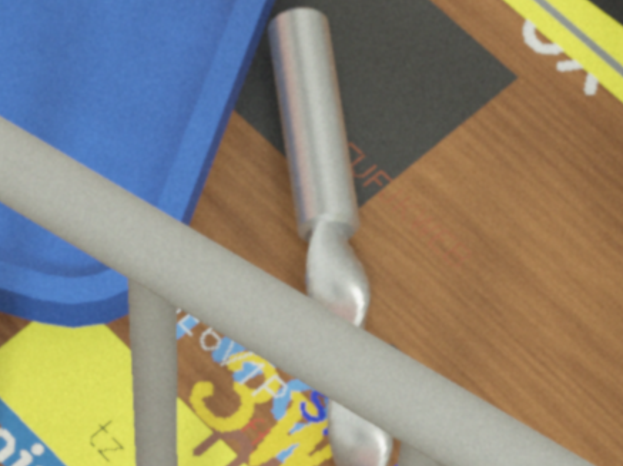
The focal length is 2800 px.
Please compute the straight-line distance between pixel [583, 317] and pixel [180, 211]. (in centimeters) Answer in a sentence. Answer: Going straight from pixel [583, 317] to pixel [180, 211] covers 8 cm.
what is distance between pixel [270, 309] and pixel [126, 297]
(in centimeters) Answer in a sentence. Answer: Pixel [270, 309] and pixel [126, 297] are 17 cm apart.
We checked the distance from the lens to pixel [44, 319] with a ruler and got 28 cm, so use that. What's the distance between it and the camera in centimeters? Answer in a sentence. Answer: Measured from the camera, pixel [44, 319] is 28 cm away.
